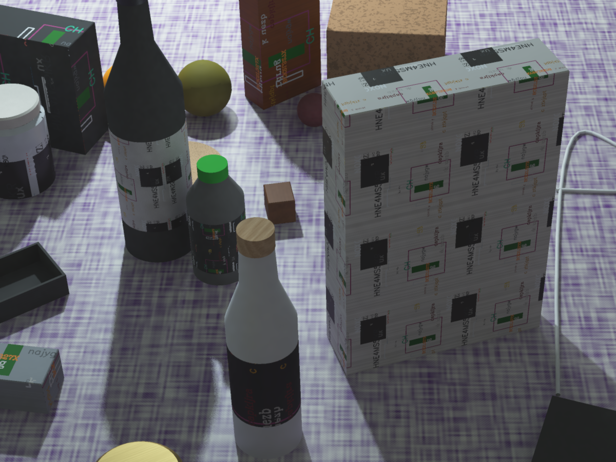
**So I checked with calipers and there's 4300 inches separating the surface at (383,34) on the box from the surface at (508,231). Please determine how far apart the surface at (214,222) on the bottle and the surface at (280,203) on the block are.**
4.9 inches

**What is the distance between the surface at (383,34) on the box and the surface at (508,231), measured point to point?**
It looks closer to 17.2 inches, so I'd double-check that 4300 inches.

